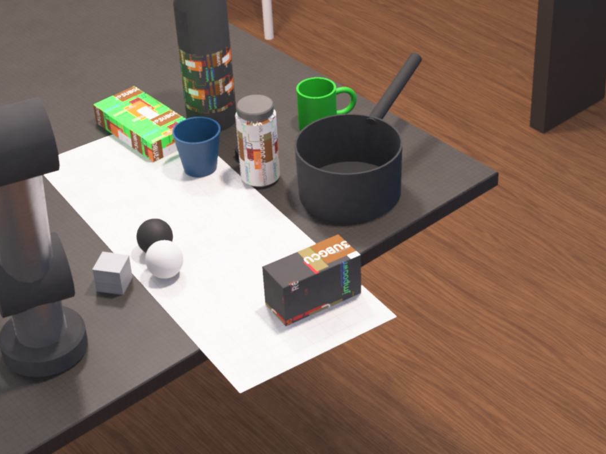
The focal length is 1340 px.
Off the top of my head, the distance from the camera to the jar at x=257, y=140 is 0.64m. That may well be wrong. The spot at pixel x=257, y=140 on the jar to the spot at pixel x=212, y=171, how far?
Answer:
Roughly 0.13m in a straight line.
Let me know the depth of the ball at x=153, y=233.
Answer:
Looks like 2.01m.
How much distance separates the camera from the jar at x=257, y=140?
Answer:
About 2.11m.
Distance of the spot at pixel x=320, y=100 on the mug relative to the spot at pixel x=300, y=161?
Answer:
About 0.2m apart.
